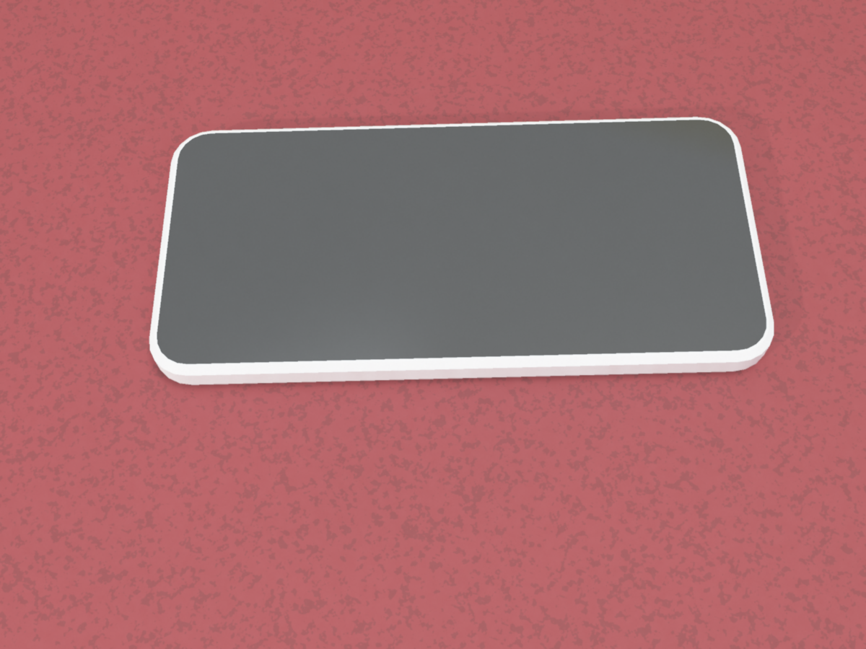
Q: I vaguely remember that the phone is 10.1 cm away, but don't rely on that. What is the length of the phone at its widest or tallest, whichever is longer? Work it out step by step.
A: Distance ≈ 24.6 cm
Endpoints: (159, 258), (758, 243)
Span in pixels = √((758 − 159)² + (258 − 243)²) = 599 px
Focal length ≈ 1050 px
True span = distance × span in pixels ÷ focal length = 24.6 × 599 ÷ 1050 = 14.0 cm
